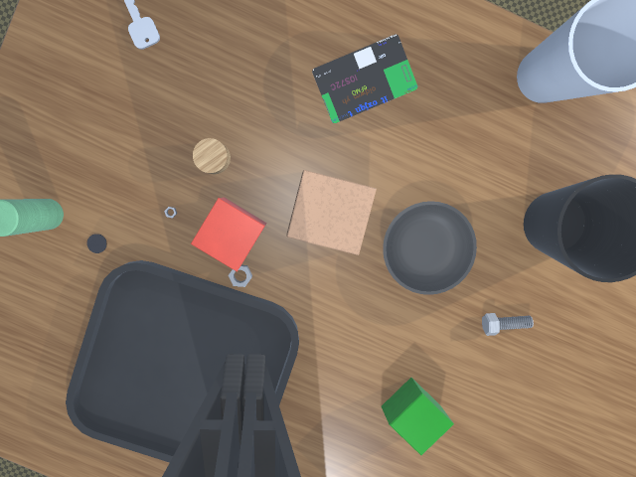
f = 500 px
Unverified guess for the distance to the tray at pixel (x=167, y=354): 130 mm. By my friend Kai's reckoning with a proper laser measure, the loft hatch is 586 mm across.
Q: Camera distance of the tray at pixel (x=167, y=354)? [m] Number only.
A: 0.477
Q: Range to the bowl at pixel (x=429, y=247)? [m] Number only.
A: 0.483
